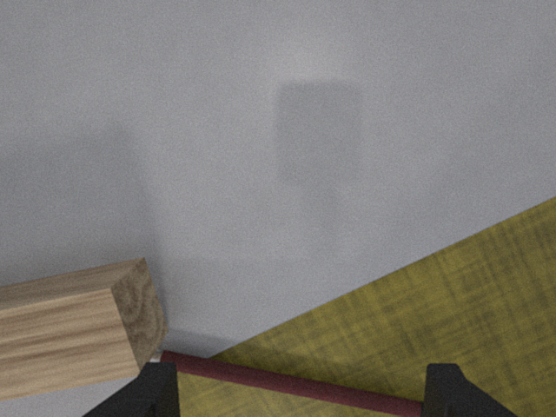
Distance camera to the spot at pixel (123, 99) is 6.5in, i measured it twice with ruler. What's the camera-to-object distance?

6.5in.

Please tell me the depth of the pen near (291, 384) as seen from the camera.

7.2in.

